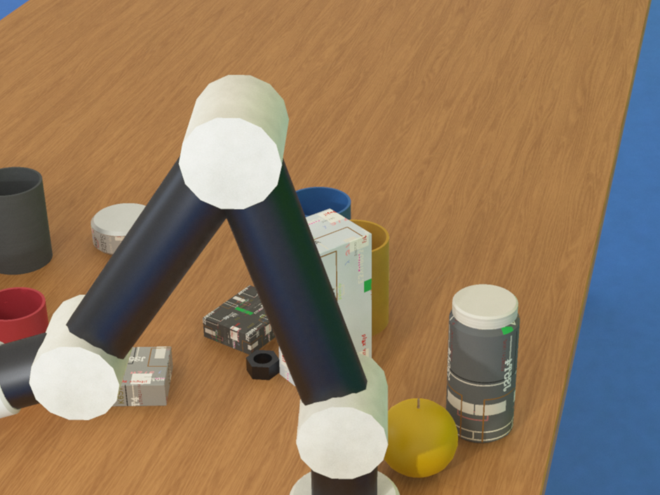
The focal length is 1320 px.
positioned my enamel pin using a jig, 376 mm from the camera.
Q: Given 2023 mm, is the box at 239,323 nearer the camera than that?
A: yes
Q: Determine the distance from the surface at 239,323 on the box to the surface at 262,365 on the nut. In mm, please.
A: 75
